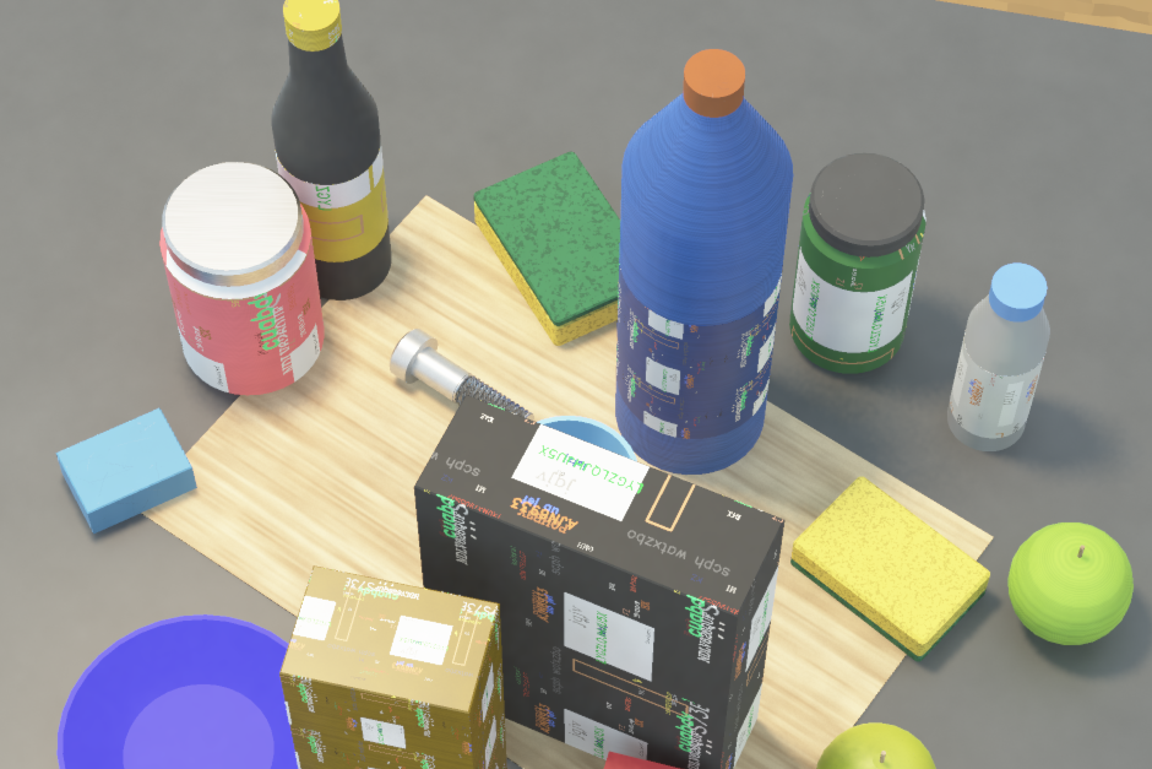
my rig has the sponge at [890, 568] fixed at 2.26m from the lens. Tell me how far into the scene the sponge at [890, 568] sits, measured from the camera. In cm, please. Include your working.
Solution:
Depth = 226.0 cm (as stated)
So the depth is 226.0 cm.
